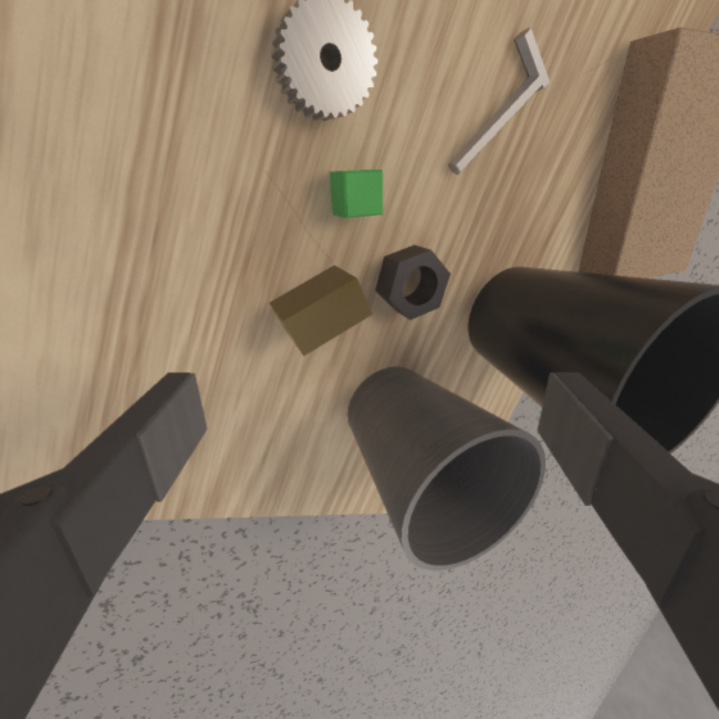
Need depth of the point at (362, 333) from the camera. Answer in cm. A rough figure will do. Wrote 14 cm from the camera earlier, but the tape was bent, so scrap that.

The point at (362, 333) sits about 22 cm away.

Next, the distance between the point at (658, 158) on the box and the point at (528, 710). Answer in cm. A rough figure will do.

Straight line: 79 cm.

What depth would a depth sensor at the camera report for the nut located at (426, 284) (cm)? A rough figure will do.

The nut located at (426, 284) sits about 21 cm away.

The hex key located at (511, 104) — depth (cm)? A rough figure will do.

Around 19 cm.

